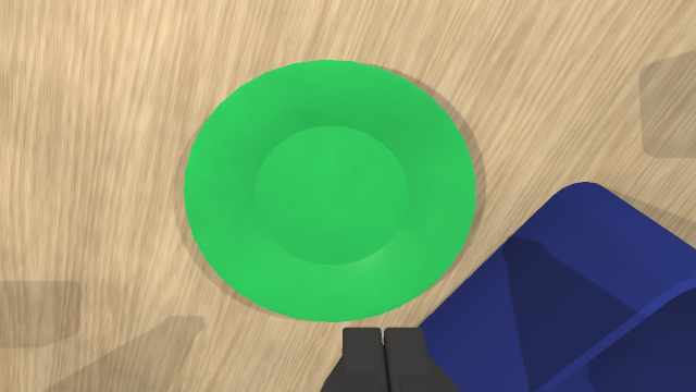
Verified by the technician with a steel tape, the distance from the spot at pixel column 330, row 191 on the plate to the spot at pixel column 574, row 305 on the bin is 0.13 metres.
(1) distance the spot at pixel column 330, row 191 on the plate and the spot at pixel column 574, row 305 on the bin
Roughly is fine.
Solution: Based on your figure, 0.13 metres.
